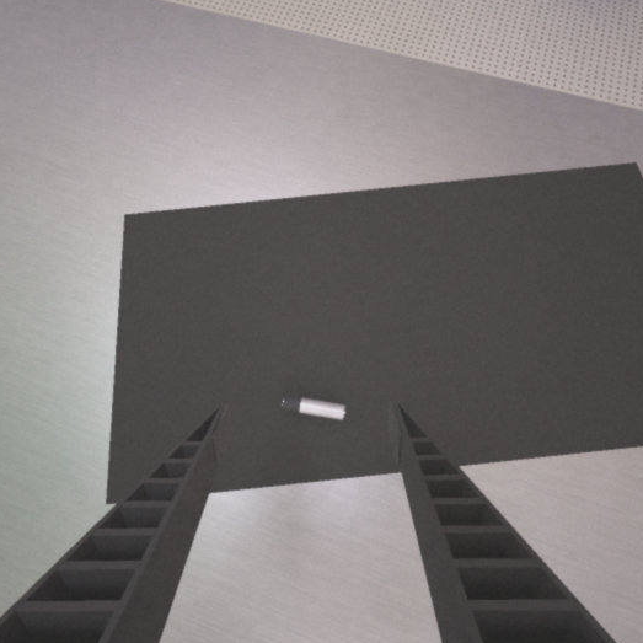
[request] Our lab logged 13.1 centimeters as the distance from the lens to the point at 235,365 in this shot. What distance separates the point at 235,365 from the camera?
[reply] 13.1 centimeters
